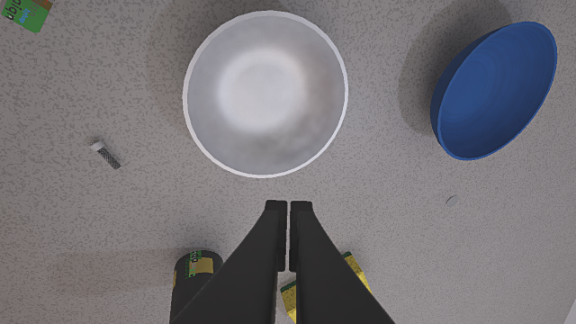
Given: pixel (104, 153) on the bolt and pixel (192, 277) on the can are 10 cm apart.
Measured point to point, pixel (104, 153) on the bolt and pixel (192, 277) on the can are 10 cm apart.
